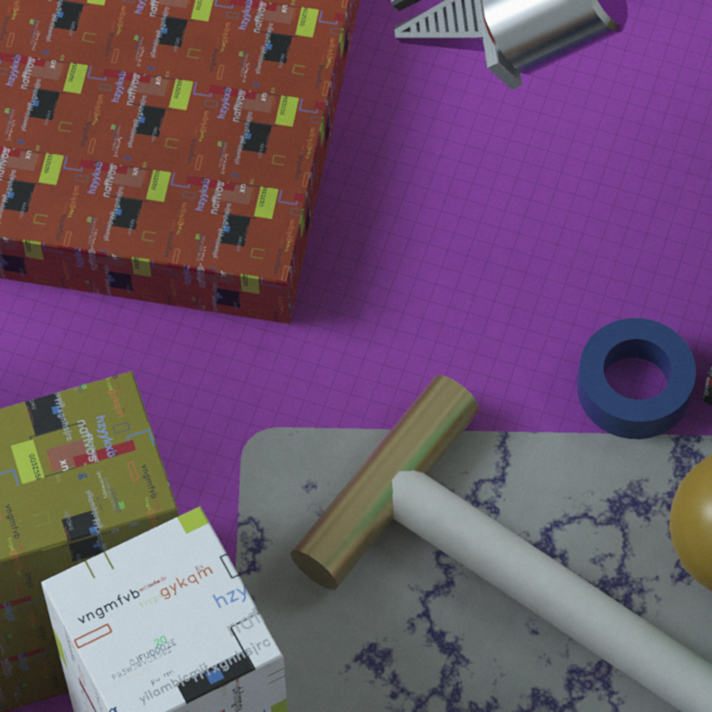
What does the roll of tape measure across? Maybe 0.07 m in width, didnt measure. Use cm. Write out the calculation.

Depth ~ 137.2 cm
Edge pixels: (579, 367), (692, 389)
Apparent size = sqrt((692 - 579)**2 + (389 - 367)**2) = 115 px
Focal length ~ 2940 px
Real size = depth * apparent size / focal length = 137.2 * 115 / 2940 = 5.4 cm
